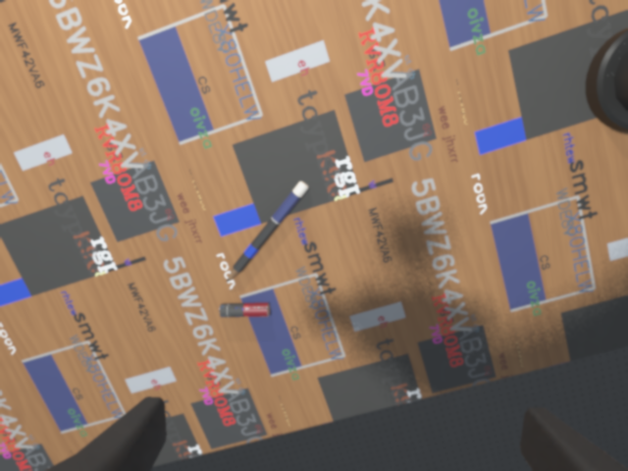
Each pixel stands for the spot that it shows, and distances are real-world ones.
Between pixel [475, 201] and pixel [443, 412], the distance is 104.7 cm.
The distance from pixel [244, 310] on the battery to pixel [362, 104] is 23.3 cm.
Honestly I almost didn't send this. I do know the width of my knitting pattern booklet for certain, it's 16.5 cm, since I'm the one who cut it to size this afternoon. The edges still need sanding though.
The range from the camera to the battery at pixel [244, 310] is 42.3 cm.
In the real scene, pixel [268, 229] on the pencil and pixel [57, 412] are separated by 33.8 cm, point to point.
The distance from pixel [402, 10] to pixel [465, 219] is 19.9 cm.
